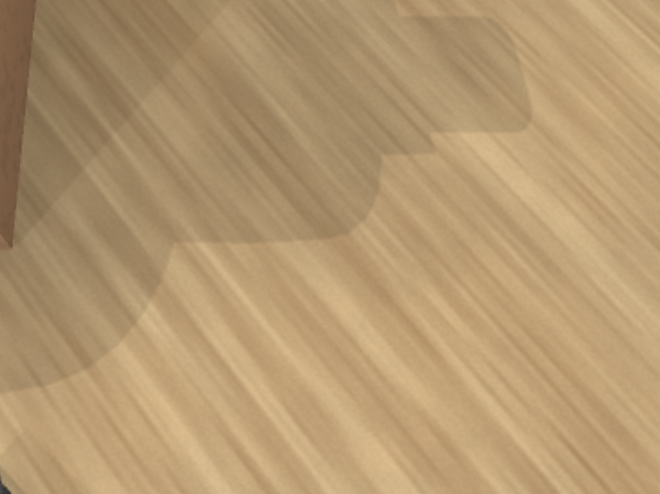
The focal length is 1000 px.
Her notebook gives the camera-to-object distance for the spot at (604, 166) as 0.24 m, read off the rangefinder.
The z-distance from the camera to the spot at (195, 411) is 0.22 m.
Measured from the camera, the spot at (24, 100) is 0.25 m away.
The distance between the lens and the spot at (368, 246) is 0.23 m.
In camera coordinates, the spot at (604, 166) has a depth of 0.24 m.
